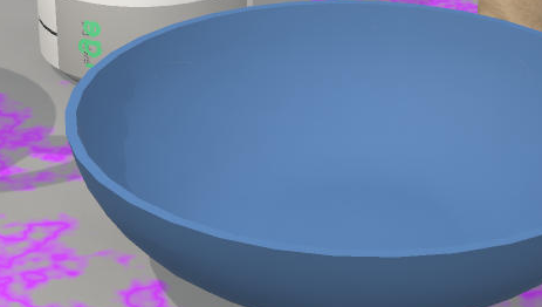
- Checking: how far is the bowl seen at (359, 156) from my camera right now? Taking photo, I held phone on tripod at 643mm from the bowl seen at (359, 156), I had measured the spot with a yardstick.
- 643mm
